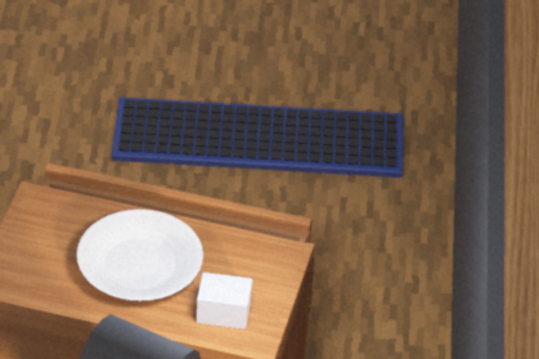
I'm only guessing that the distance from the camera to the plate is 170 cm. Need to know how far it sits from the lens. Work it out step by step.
Actual size ≈ 16.0 cm
Edge pixels: (77, 254), (202, 254)
Apparent size = 202 − 77 = 125 px
Focal length ≈ 2310 px
Distance = focal length × actual size / apparent size = 2310 × 16.0 / 125 = 295.7 cm
